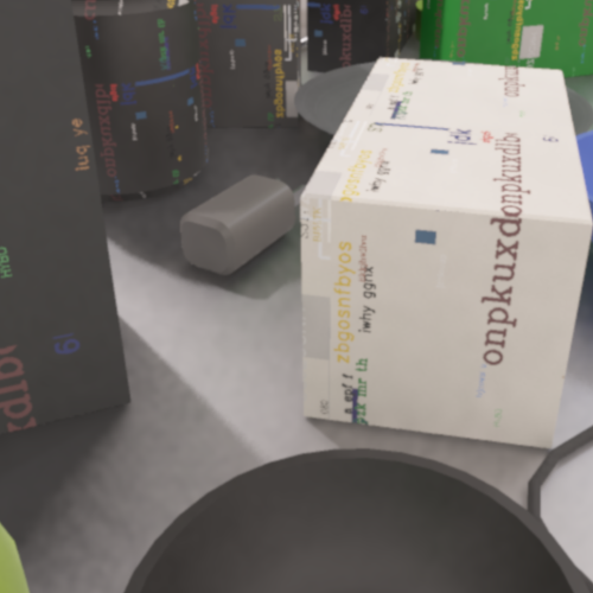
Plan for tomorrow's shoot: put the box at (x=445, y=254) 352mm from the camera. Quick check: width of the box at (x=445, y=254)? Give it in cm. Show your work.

Distance ≈ 18.9 cm
Edge pixels: (301, 226), (585, 263)
Size in pixels = √((585 − 301)² + (263 − 226)²) = 286 px
Focal length ≈ 780 px
True size = distance × size in pixels ÷ focal length = 18.9 × 286 ÷ 780 = 6.9 cm
